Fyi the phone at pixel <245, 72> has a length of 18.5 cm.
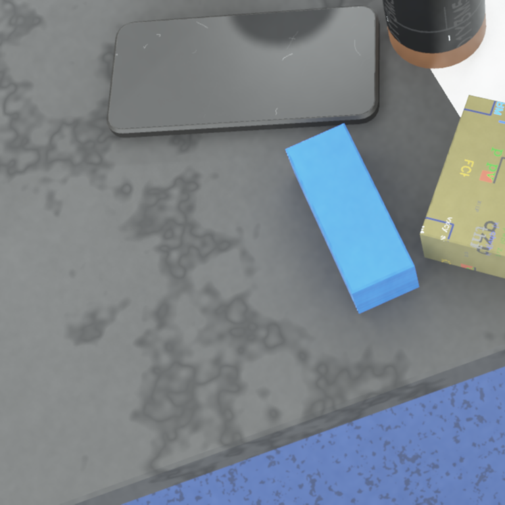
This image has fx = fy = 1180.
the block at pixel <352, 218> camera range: 71.4 cm.
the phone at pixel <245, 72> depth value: 79.8 cm.
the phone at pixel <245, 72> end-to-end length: 18.5 cm.
